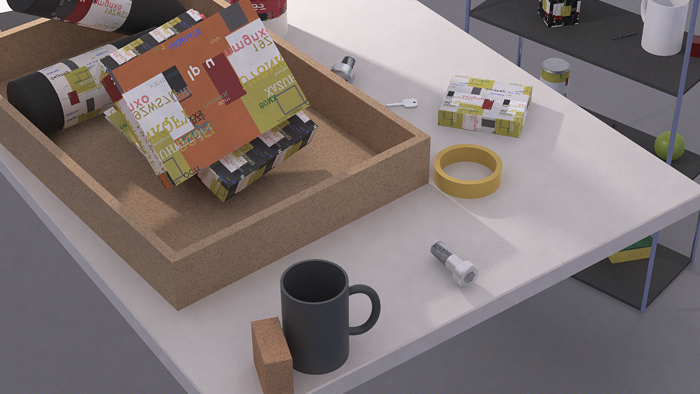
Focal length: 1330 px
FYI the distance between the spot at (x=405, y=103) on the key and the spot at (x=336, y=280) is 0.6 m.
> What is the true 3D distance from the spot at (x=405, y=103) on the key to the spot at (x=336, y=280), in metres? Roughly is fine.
0.6
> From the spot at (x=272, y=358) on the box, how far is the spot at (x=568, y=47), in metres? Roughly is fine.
1.8
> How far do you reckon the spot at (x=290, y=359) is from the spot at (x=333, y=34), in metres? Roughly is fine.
1
